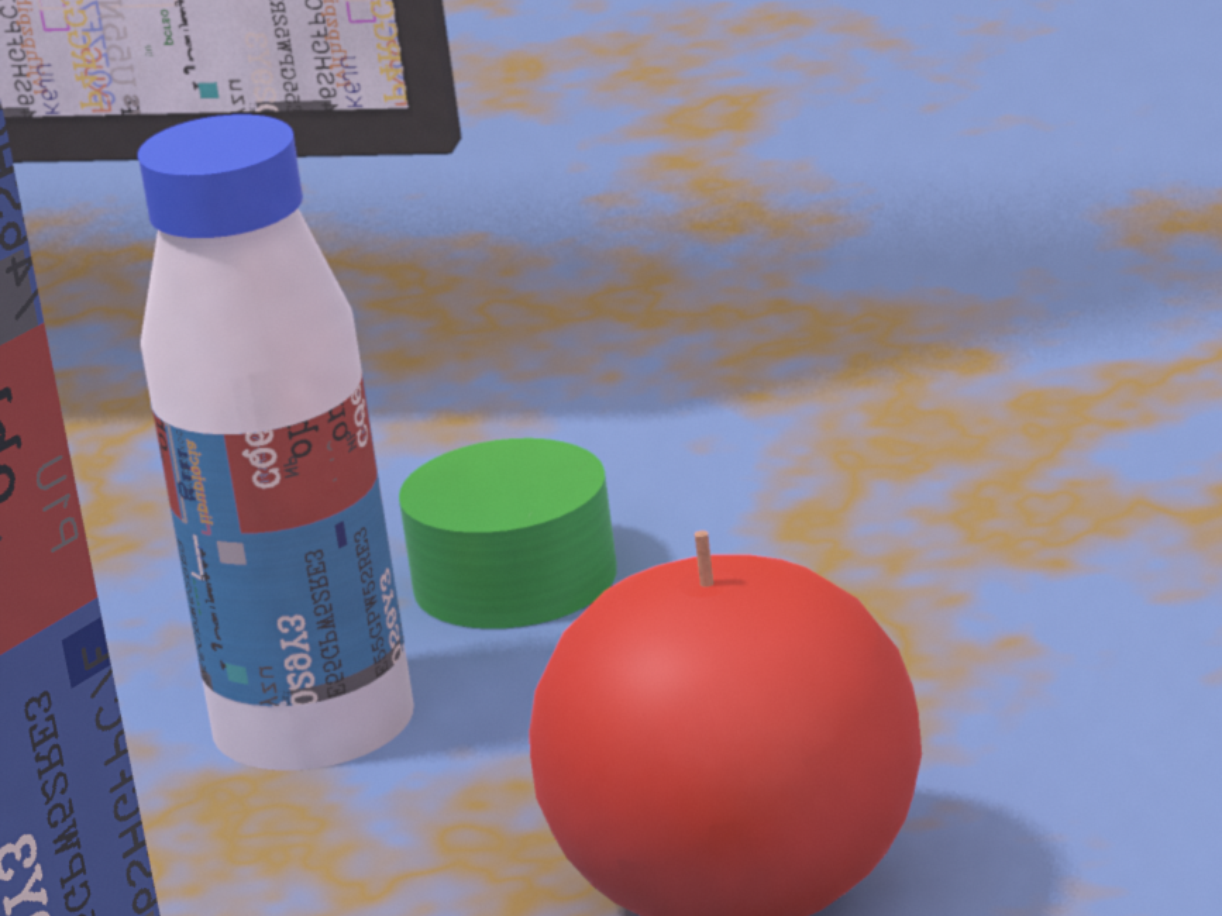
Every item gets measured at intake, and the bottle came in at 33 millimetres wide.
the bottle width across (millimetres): 33
